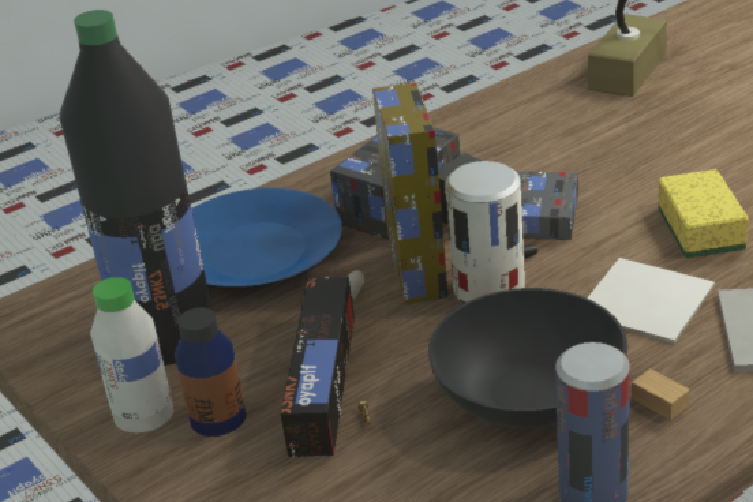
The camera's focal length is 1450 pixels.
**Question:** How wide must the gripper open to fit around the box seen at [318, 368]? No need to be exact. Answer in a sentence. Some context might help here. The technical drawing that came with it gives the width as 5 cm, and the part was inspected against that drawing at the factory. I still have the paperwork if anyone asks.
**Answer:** The box seen at [318, 368] measures 5 cm across.

